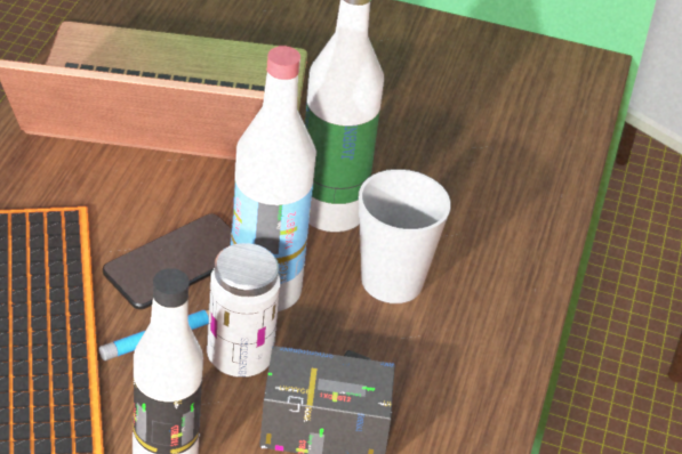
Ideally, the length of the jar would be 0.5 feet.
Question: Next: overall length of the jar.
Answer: Approx. 0.4 feet

